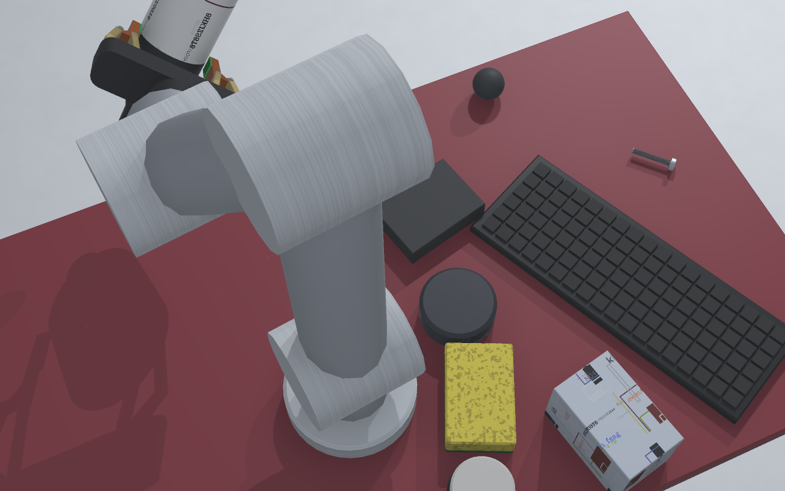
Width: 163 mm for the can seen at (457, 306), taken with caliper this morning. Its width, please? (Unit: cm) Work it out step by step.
True span ~ 16.3 cm (given)
There's nothing to calculate: the width is 16.3 cm.
